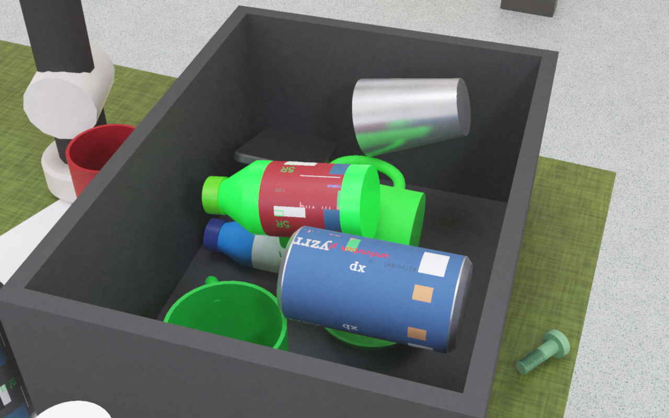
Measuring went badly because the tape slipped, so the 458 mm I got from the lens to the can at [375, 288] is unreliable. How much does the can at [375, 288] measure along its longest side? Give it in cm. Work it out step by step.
Depth ≈ 55.7 cm
Edges: (280, 269), (467, 307)
Apparent size = √((467 - 280)² + (307 - 269)²) = 191 px
Focal length ≈ 850 px
Real size = depth · apparent size / focal length = 55.7 · 191 / 850 = 12.5 cm
